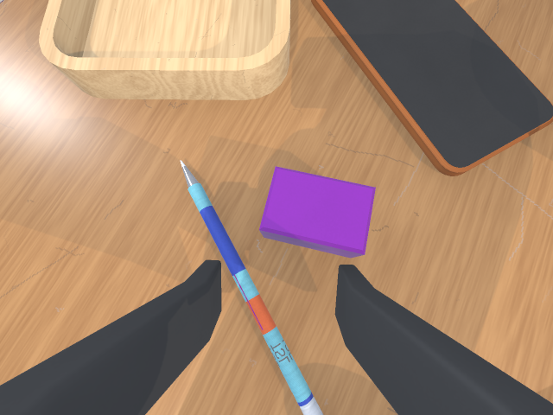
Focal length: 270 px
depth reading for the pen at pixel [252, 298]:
0.12 meters
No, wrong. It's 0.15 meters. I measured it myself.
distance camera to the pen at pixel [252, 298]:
0.15 meters
